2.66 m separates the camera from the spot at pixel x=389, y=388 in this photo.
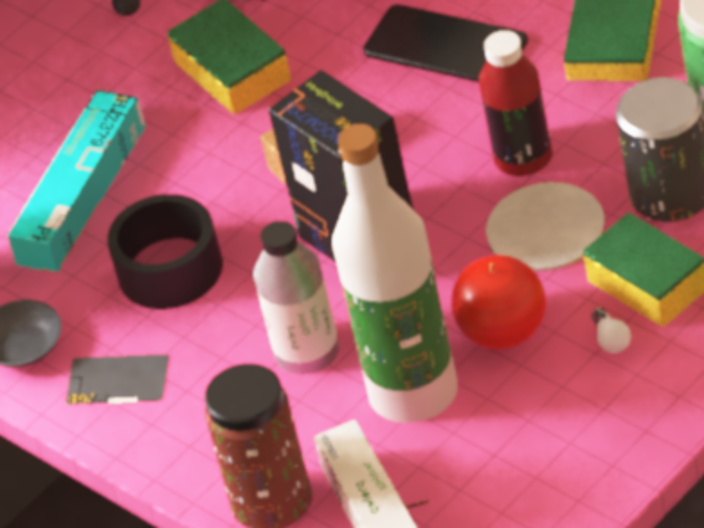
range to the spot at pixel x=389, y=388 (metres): 2.66
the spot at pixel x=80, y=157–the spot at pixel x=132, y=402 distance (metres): 0.21
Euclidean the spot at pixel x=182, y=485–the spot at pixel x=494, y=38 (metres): 0.36
